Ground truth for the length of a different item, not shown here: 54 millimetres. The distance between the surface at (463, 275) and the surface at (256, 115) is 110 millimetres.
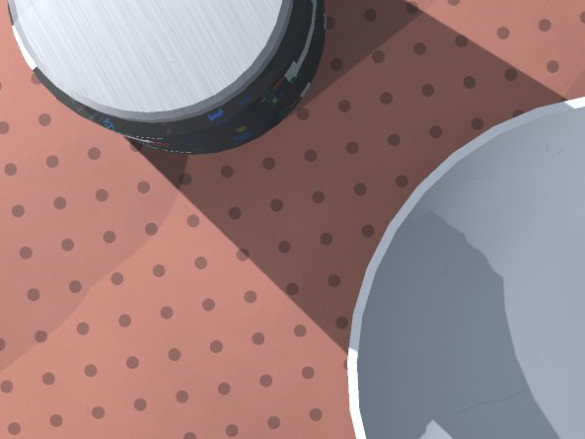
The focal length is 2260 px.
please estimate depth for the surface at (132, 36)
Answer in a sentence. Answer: Along the camera's viewing axis, the surface at (132, 36) is 722 millimetres out.
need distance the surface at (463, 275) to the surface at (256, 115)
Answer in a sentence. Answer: The surface at (463, 275) and the surface at (256, 115) are 110 millimetres apart.
